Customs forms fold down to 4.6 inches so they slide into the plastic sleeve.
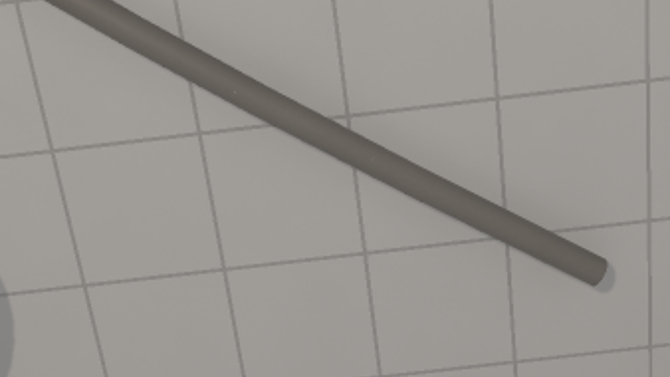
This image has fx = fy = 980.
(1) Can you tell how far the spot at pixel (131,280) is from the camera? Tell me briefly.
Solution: Relative to the camera, the spot at pixel (131,280) sits at a depth of 8.7 inches.
